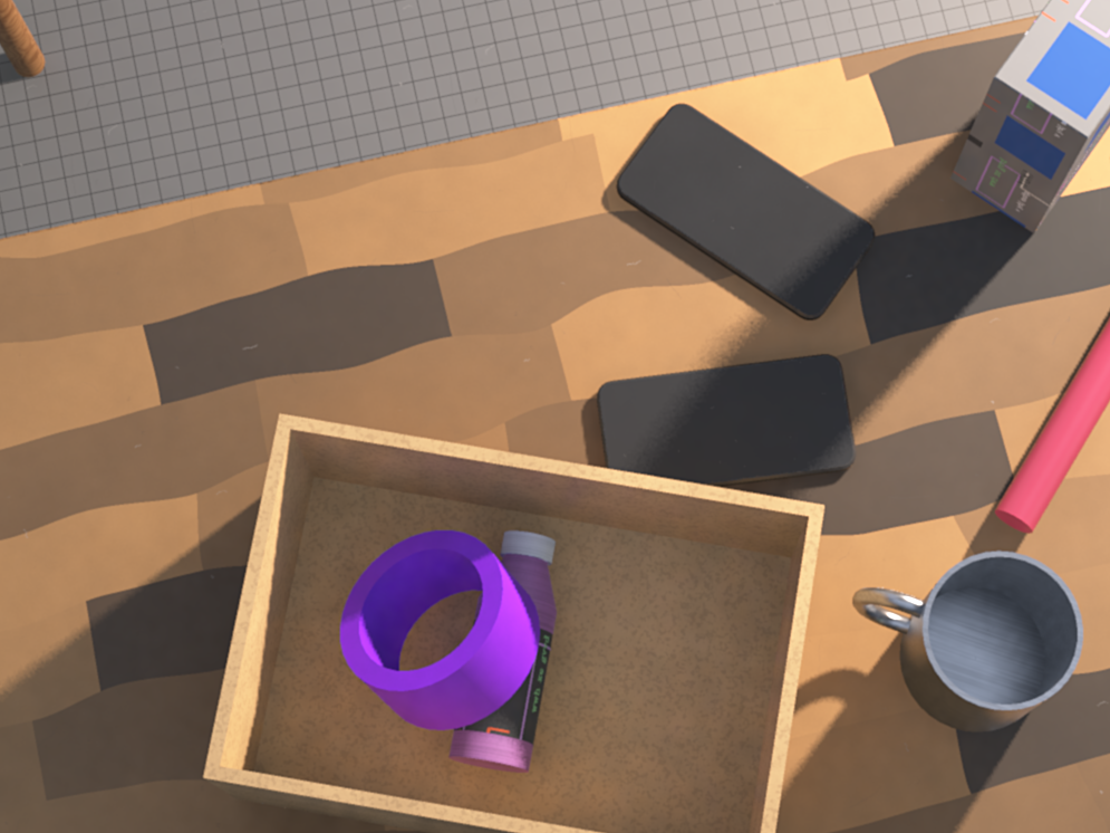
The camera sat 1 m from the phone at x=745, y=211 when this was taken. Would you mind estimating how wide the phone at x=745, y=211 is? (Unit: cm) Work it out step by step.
Distance from the camera = 100.0 cm (your figure)
Opposite edges: (713, 259), (777, 163)
Apparent span = sqrt((777 - 713)^2 + (259 - 163)^2) = 115 px
Focal length: about 2390 px
Real span = distance from the camera * apparent span / focal length = 100.0 * 115 / 2390 = 4.8 cm
